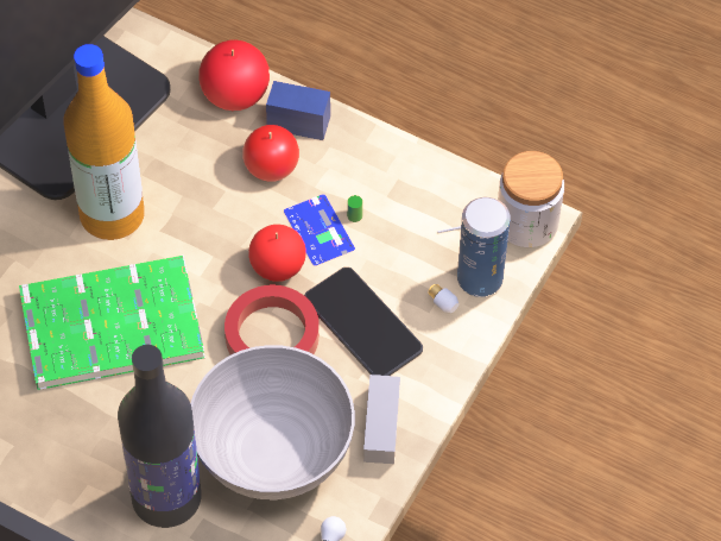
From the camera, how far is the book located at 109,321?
Seen from the camera, the book located at 109,321 lies at a depth of 263 cm.
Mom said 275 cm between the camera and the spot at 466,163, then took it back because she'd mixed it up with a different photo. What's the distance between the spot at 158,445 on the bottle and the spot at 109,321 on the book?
A string stretched from the spot at 158,445 on the bottle to the spot at 109,321 on the book would measure 31 cm.
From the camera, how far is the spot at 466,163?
Along the camera's viewing axis, the spot at 466,163 is 277 cm out.
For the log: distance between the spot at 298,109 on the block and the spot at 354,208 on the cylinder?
Taking depth into account, the spot at 298,109 on the block and the spot at 354,208 on the cylinder are 14 cm apart.
